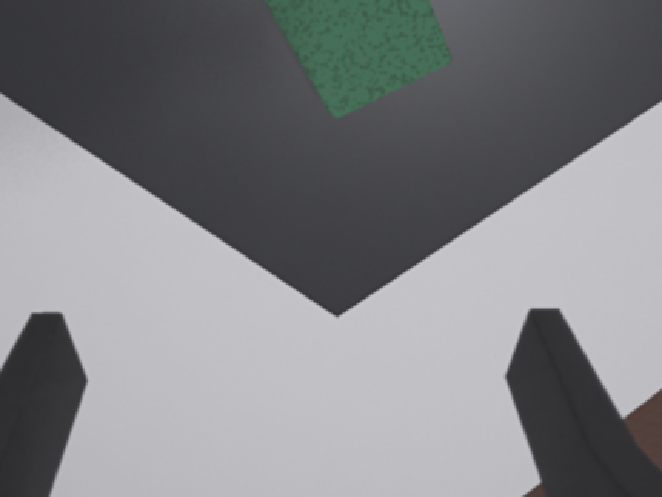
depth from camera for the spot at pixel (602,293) Around 45.4 centimetres
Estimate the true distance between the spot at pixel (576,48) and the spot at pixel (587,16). Around 1.8 centimetres
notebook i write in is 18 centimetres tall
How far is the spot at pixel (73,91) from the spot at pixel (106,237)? Around 10.8 centimetres
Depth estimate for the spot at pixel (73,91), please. Around 30.8 centimetres
